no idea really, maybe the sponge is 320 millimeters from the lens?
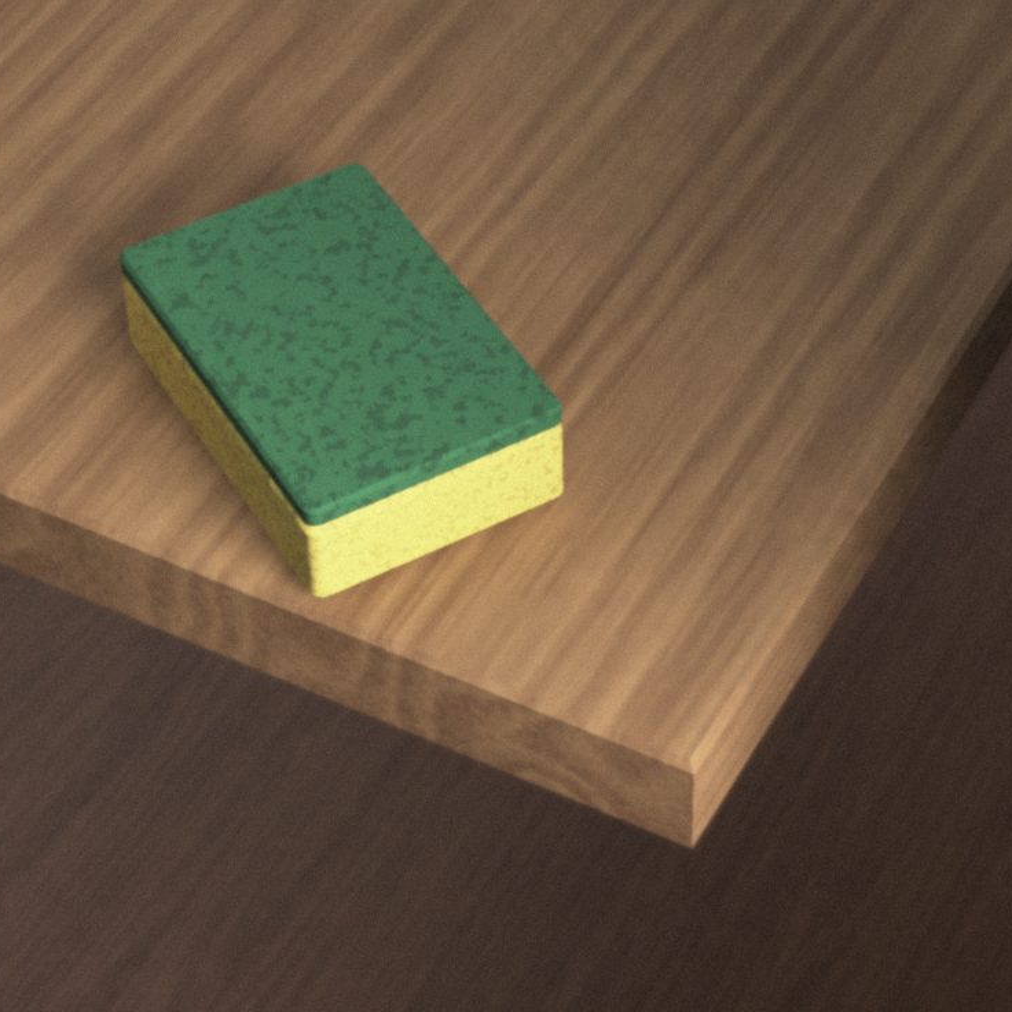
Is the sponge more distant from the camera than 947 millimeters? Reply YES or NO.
NO

